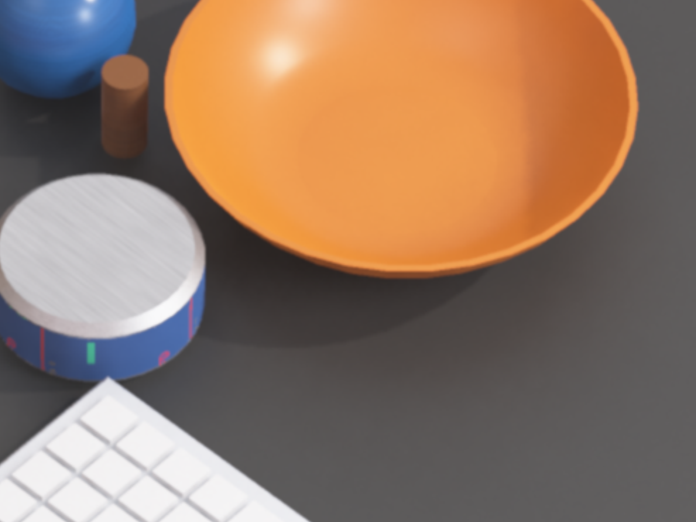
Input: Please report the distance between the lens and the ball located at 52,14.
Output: 7.5 feet
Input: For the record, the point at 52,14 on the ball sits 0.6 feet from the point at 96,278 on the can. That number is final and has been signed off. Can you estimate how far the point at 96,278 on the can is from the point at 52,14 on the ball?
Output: 0.6 feet
